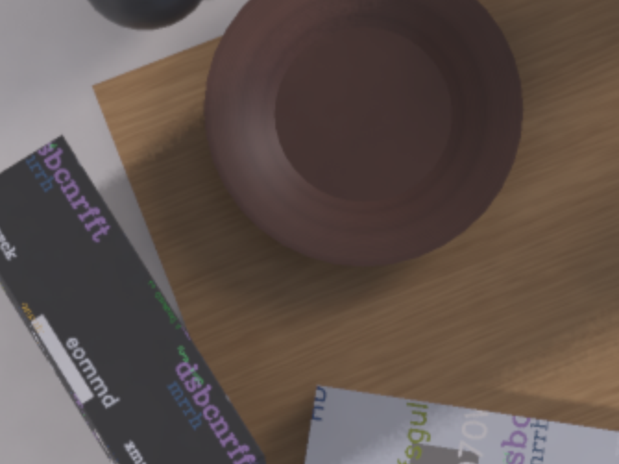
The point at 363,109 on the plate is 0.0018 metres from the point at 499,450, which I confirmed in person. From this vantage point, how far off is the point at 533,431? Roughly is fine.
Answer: Approximately 1.9 metres.
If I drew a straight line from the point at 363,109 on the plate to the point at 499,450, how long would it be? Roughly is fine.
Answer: I think there's been a mix-up: it looks like 0.2 metres, not 0.0018 metres.
